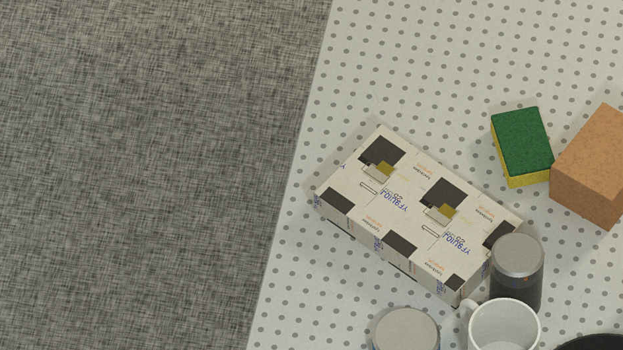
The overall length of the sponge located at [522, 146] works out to 10 cm.
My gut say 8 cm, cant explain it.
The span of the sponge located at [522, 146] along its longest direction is 10 cm.
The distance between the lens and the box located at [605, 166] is 385 cm.
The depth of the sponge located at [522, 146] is 392 cm.
